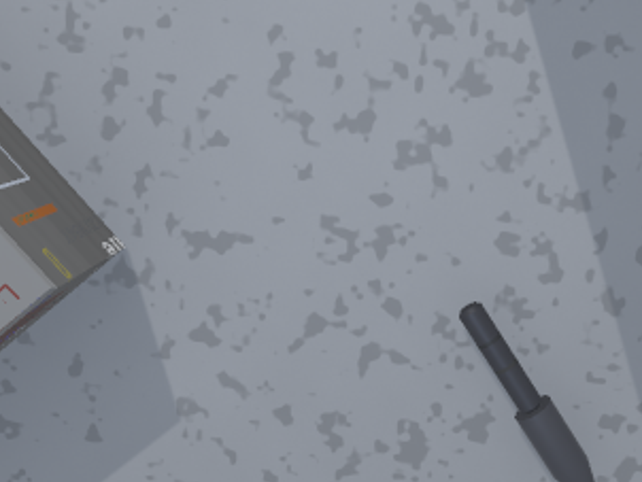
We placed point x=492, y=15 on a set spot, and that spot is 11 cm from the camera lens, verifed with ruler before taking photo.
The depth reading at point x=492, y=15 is 11 cm.
